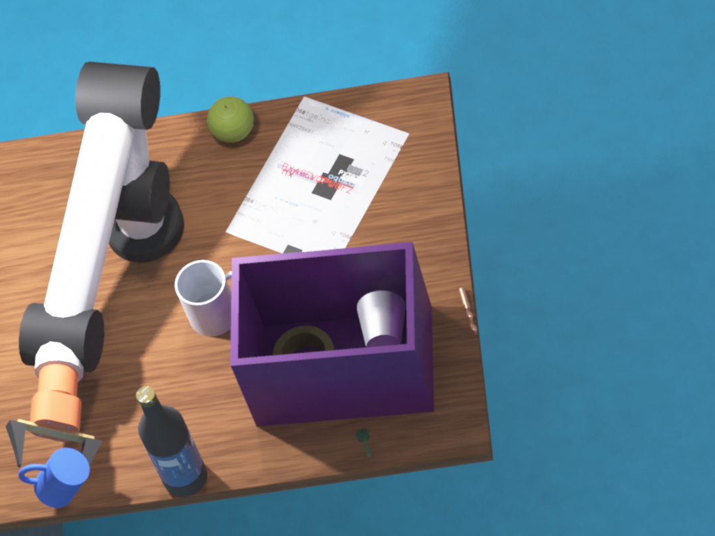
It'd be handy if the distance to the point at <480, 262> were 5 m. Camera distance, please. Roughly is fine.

6.3 m

